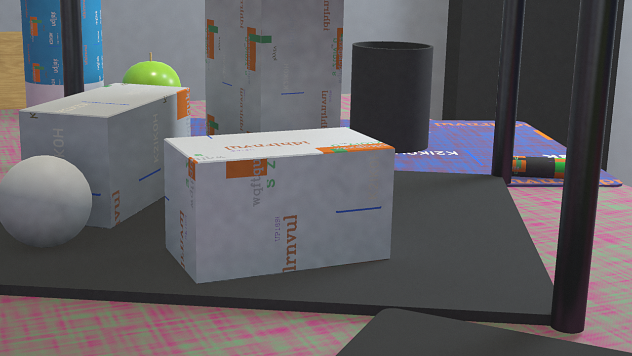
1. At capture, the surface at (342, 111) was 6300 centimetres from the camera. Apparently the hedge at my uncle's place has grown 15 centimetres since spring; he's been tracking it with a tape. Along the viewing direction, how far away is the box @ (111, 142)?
58.3 centimetres
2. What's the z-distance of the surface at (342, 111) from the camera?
I think there's been a mix-up: it looks like 110.8 centimetres, not 6300 centimetres.
